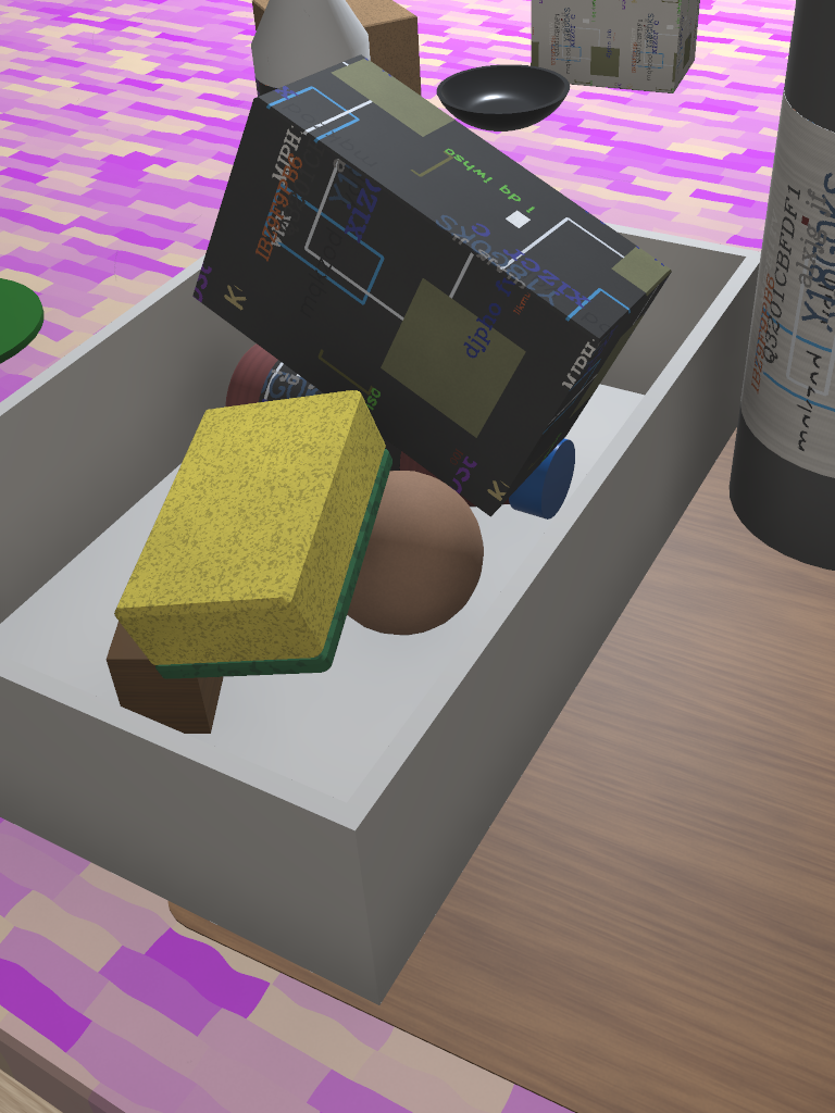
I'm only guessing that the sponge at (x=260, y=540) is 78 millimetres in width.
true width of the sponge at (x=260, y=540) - 63 millimetres
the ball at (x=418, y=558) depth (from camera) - 392 millimetres
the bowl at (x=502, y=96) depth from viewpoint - 795 millimetres
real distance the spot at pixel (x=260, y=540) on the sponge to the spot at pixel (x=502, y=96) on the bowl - 538 millimetres
